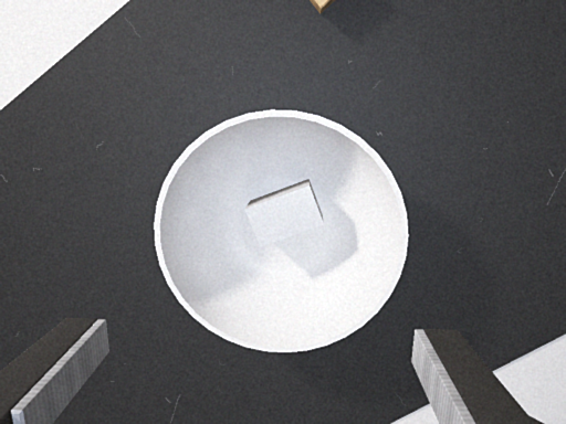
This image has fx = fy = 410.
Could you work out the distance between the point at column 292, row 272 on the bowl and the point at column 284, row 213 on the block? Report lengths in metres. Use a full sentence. Going straight from the point at column 292, row 272 on the bowl to the point at column 284, row 213 on the block covers 0.05 m.
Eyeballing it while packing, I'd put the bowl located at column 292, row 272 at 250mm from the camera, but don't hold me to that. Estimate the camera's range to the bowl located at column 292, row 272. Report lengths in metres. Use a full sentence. The depth of the bowl located at column 292, row 272 is 0.257 m.
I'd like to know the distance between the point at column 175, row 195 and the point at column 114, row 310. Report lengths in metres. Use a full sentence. In the real scene, the point at column 175, row 195 and the point at column 114, row 310 are separated by 0.109 m, point to point.
